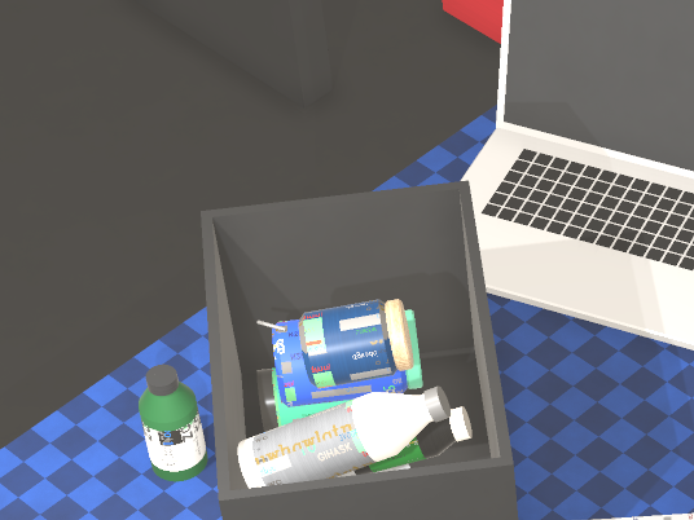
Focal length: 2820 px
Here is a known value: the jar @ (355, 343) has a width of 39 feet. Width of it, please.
That 39 feet doesn't fit this picture. I'd estimate 0.2 feet.
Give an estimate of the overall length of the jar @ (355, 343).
I'd put the jar @ (355, 343) at 0.3 feet.
